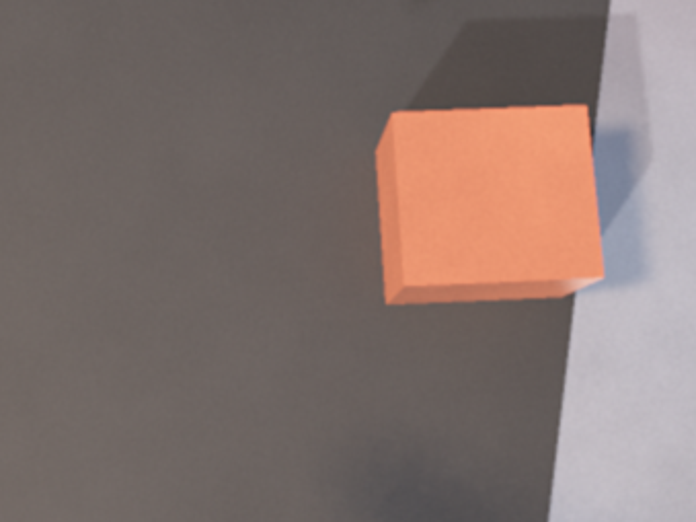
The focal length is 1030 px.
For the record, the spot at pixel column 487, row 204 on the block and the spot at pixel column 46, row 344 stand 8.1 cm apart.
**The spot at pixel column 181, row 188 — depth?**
18.9 cm

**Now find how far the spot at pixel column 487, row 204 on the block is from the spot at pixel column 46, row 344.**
8.1 cm

